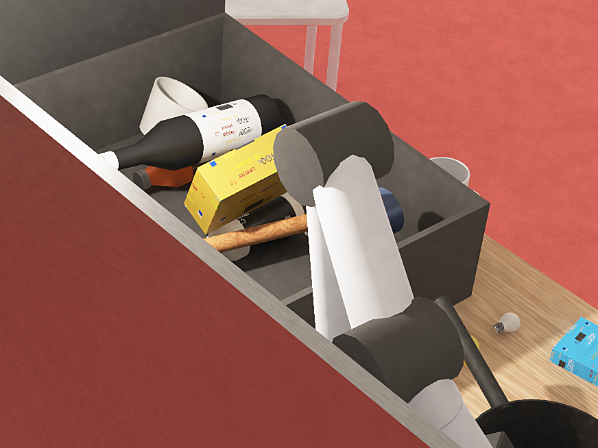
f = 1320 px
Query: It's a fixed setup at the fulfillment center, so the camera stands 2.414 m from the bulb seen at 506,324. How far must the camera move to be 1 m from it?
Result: 1.414 m.
